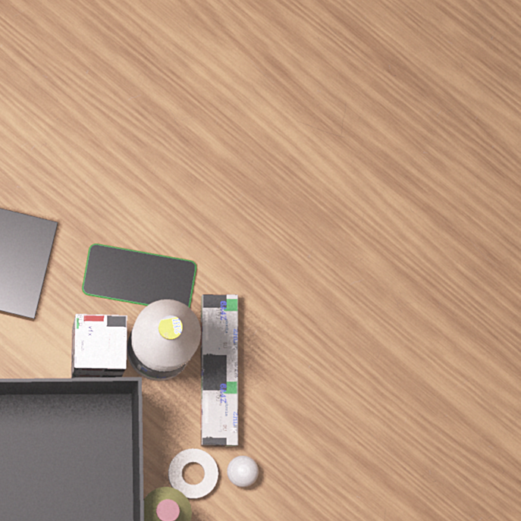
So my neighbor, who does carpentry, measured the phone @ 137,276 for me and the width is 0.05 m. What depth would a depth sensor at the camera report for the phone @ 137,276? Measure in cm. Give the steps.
Real size = 5.0 cm (as stated)
Edge pixels: (134, 304), (143, 252)
Size in pixels = √((143 − 134)² + (304 − 252)²) = 53 px
Focal length ≈ 3890 px
Distance = focal length × real size / size in pixels = 3890 × 5.0 / 53 = 367.0 cm
